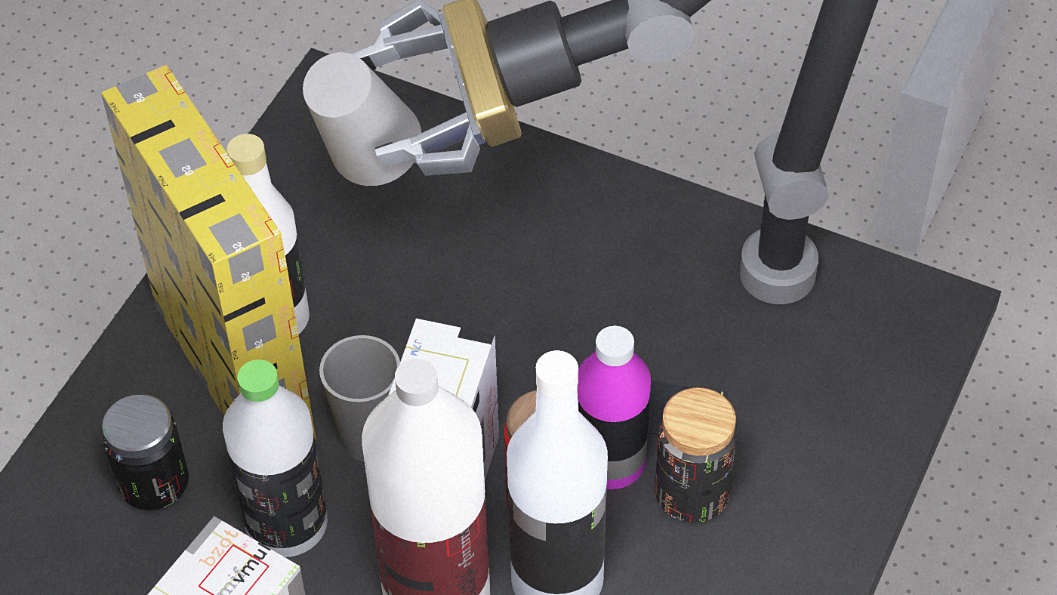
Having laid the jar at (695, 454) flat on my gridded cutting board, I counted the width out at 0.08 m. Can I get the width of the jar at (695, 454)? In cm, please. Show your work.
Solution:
Physical span ≈ 8.0 cm (given)
No estimate is needed, so the answer is 8.0 cm.
